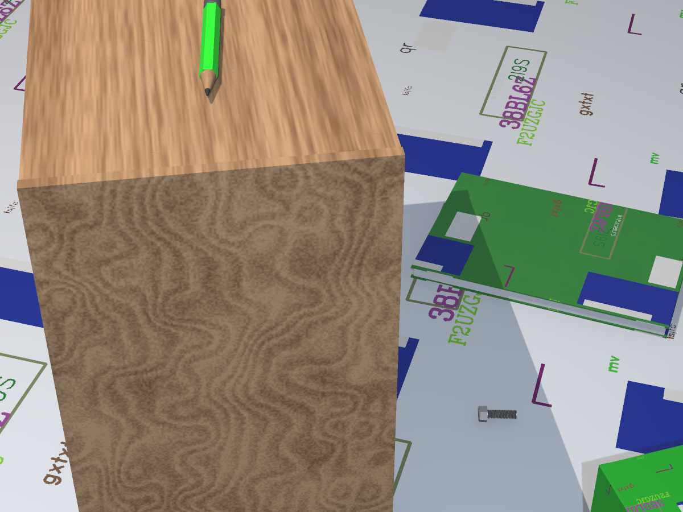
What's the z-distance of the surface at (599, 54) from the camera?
1216 mm, roughly.

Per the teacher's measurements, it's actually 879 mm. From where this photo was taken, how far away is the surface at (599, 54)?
The depth is 879 mm.

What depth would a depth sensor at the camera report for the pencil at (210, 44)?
Depth: 490 mm.

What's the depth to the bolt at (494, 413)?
615 mm.

